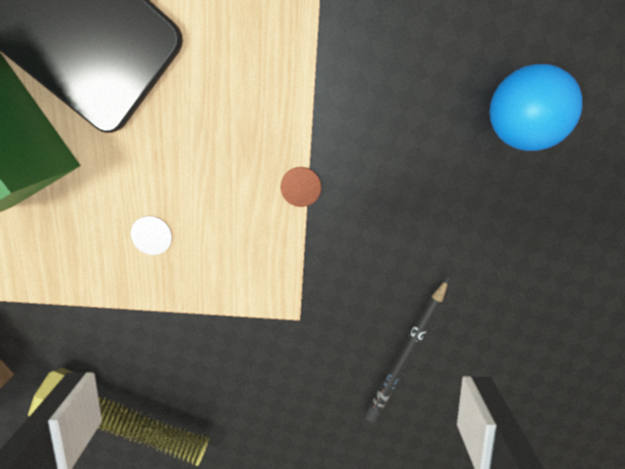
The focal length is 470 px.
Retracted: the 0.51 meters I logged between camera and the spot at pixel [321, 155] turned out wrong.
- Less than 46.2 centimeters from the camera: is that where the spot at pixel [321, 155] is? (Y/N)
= Y
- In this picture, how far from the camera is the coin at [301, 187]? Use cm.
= 27.8
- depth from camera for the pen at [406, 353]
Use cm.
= 30.7
